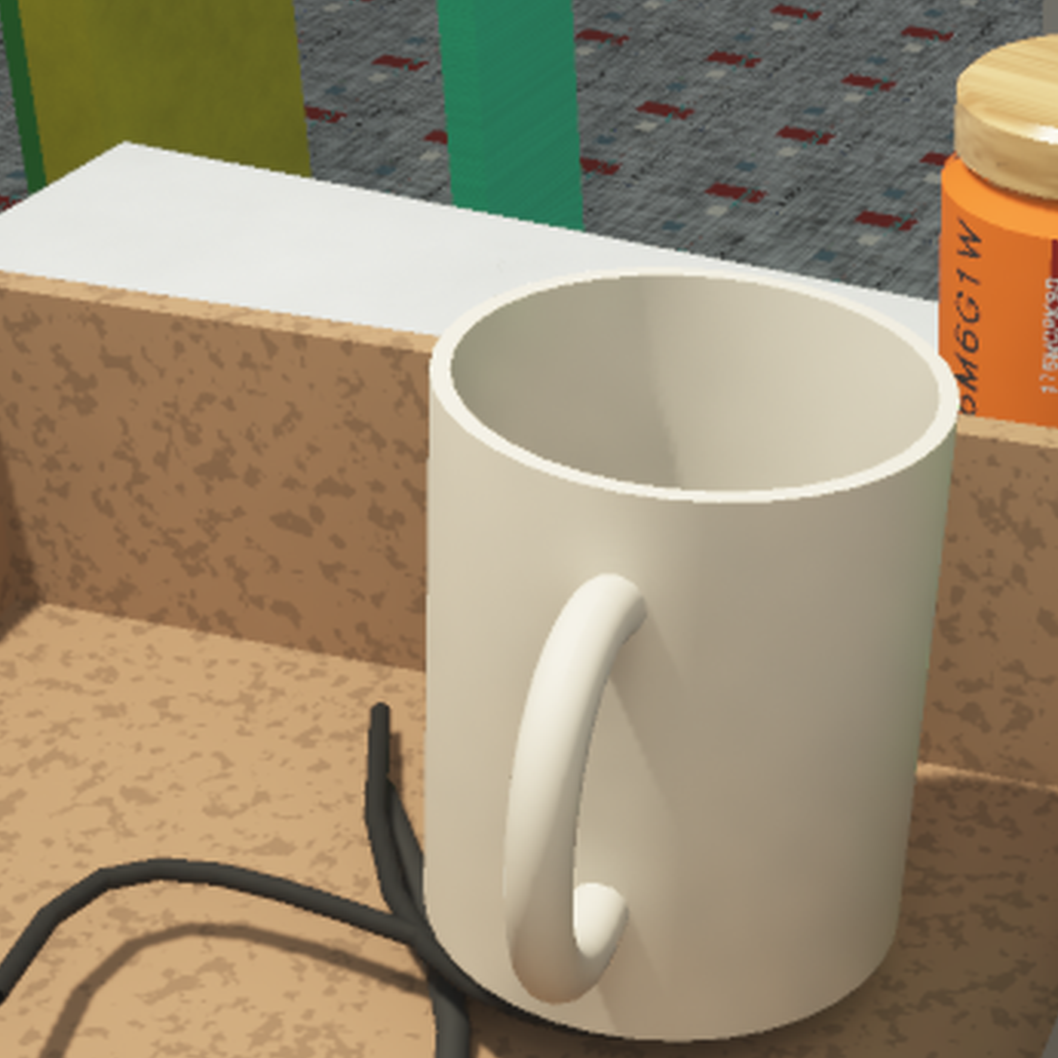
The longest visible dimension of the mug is 4.9 inches.
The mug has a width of 3.1 inches.
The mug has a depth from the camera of 16.7 inches.
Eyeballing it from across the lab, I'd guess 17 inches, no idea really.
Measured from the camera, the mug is 16.7 inches away.
